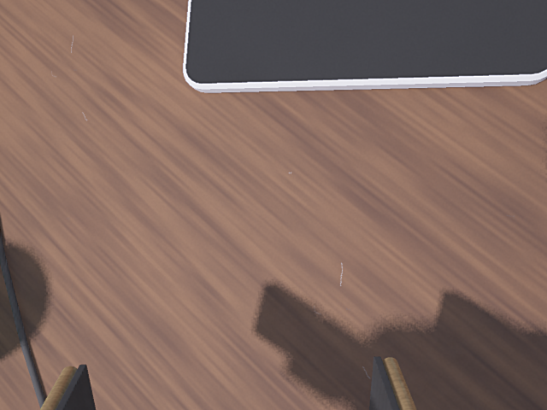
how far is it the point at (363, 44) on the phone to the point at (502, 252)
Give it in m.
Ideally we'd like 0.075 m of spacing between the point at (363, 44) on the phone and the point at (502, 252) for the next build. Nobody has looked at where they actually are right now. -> 0.102 m
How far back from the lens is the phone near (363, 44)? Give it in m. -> 0.193 m
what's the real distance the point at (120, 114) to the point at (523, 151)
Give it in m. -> 0.185 m
